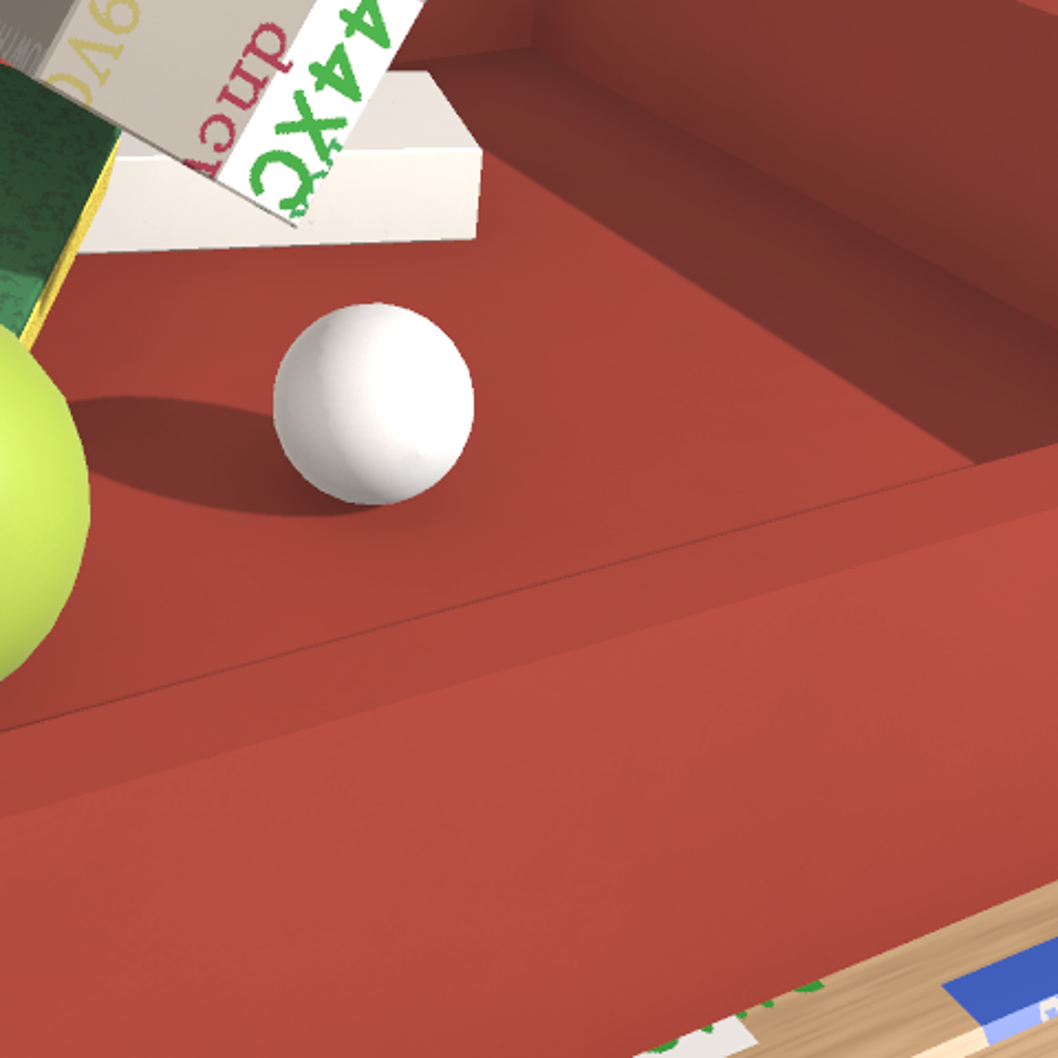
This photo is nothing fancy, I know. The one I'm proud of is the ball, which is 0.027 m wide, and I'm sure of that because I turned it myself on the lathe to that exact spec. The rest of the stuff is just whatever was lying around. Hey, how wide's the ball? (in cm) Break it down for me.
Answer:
Physical size = 2.7 cm (as stated)
Answer: 2.7 cm
